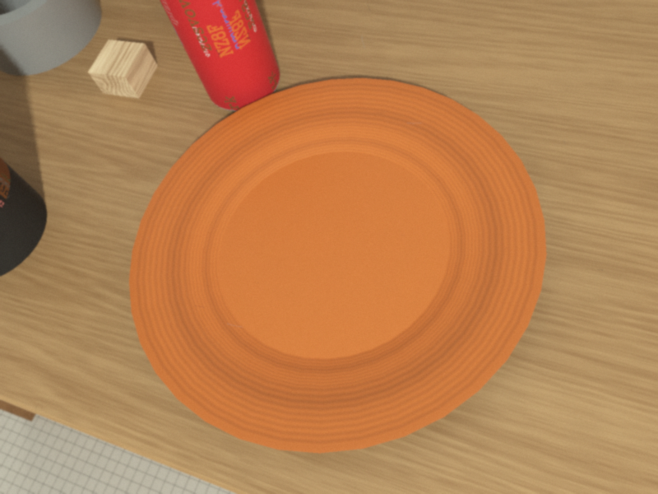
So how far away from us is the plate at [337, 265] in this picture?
35.5 centimetres
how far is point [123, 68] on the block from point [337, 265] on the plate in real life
22.2 centimetres
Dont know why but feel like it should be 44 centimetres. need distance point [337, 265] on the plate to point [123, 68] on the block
22.2 centimetres
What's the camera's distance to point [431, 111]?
38.3 centimetres
